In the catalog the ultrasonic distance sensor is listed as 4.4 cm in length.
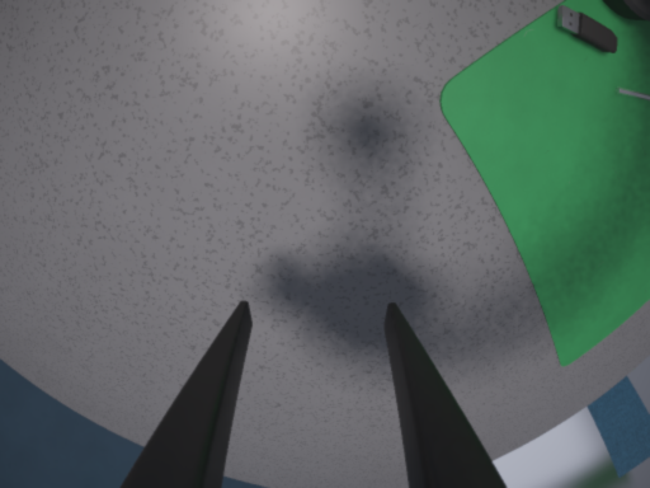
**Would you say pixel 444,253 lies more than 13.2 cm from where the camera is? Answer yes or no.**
yes

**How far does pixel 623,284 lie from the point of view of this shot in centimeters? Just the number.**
19.8

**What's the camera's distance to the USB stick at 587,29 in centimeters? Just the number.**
9

